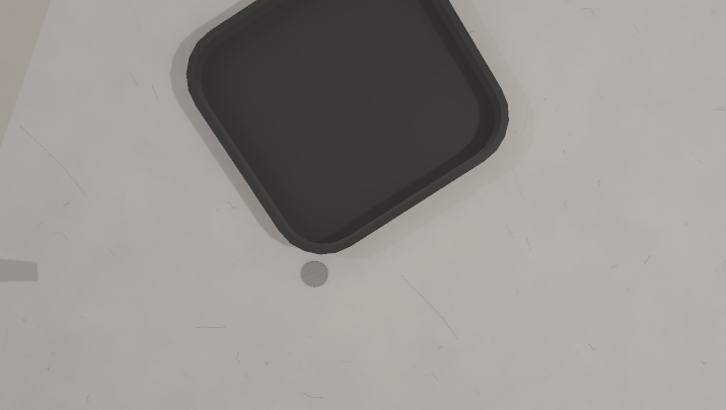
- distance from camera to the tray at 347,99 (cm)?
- 39.8 cm from the camera.
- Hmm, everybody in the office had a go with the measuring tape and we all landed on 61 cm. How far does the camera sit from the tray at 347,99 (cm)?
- 61 cm, going by the figure you gave.
